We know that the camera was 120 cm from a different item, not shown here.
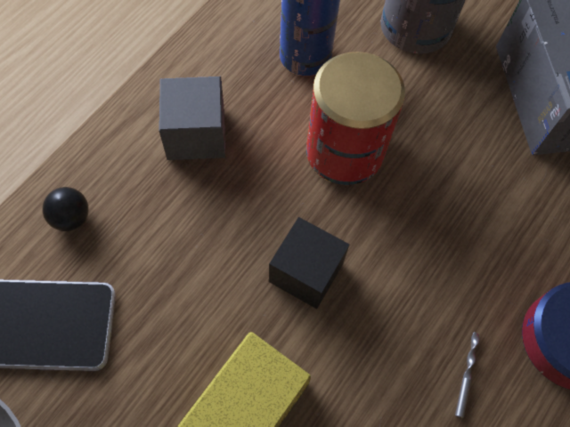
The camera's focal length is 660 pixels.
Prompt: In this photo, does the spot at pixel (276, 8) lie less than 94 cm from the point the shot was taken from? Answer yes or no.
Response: Yes

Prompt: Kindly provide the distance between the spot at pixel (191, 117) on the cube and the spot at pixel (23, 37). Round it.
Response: Roughly 104 cm

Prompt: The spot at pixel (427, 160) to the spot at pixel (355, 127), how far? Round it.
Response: Roughly 14 cm

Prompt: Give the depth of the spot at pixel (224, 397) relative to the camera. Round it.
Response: Roughly 51 cm

